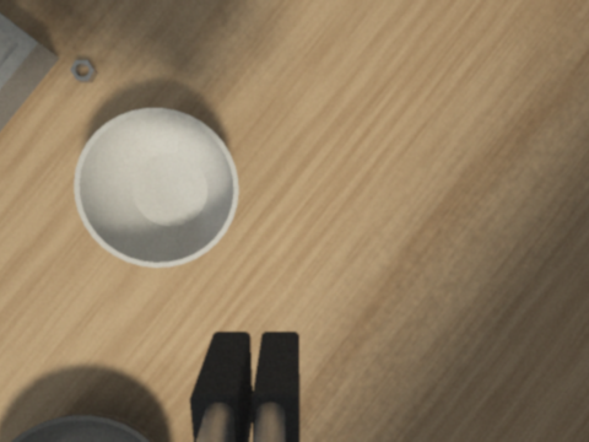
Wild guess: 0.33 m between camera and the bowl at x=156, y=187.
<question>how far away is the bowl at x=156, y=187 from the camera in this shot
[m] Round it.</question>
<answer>0.27 m</answer>
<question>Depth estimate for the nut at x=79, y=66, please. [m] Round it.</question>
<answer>0.26 m</answer>
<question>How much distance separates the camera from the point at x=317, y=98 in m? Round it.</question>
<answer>0.28 m</answer>
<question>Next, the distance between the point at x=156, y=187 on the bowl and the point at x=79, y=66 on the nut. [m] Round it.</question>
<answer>0.09 m</answer>
